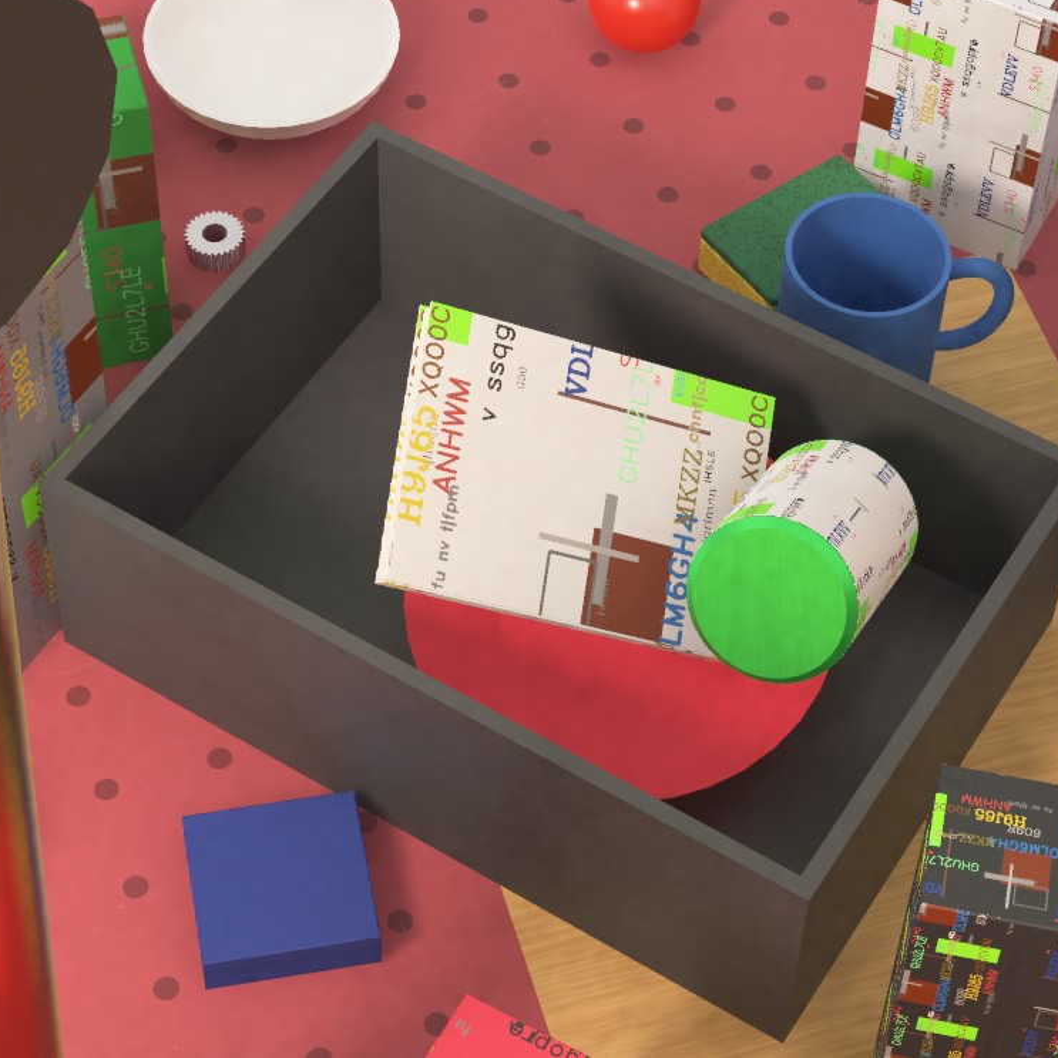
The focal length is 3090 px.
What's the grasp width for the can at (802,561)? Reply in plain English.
roughly 0.07 m
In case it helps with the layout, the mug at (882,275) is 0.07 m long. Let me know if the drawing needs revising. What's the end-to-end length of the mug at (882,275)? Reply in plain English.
You said it's 0.07 m.
